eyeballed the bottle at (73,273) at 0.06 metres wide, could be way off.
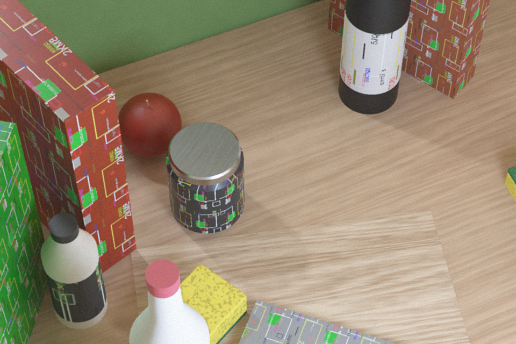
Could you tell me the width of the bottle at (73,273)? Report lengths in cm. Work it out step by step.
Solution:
Depth ≈ 135.1 cm
Edges: (46, 277), (100, 263)
Apparent size = √((100 − 46)² + (277 − 263)²) = 56 px
Focal length ≈ 1270 px
True size = depth × apparent size / focal length = 135.1 × 56 / 1270 = 6.0 cm
